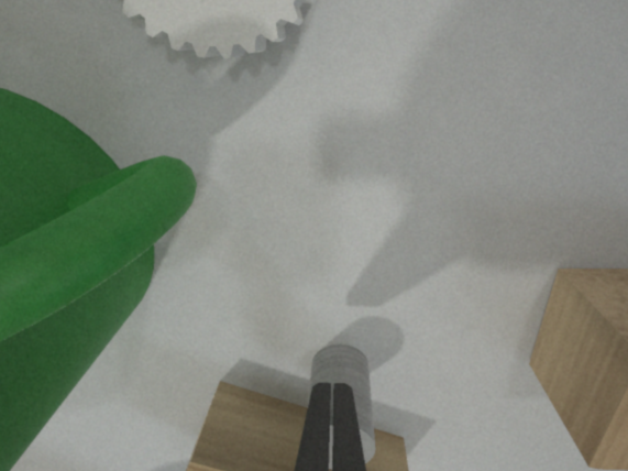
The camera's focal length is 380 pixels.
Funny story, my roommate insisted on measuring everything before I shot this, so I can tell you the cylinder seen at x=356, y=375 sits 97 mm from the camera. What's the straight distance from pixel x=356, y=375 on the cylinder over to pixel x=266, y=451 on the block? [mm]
~33 mm
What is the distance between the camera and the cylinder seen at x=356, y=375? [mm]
97 mm
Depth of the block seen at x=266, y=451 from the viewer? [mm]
~102 mm
